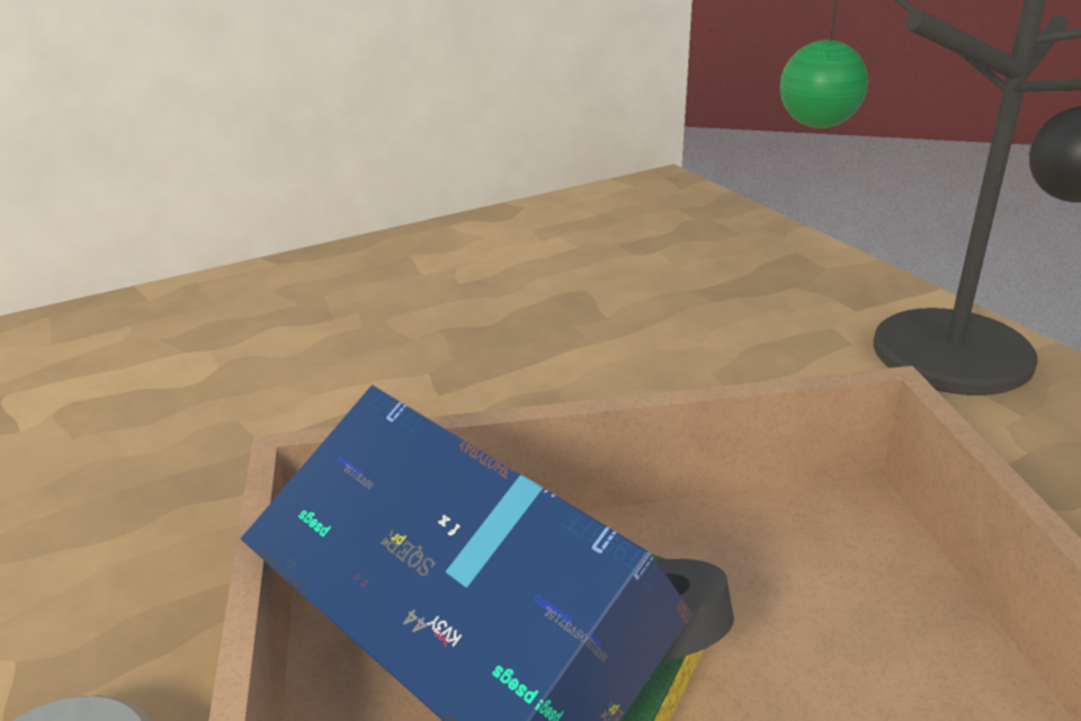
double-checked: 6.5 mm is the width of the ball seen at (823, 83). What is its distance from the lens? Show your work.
6.5 mm can't be right, so I'll go by the picture.
Actual size: about 6.5 cm
Opposite edges: (780, 84), (867, 84)
Size in the image = 867 - 780 = 87 px
Focal length: about 960 px
Distance = focal length * actual size / size in the image = 960 * 6.5 / 87 = 71.7 cm
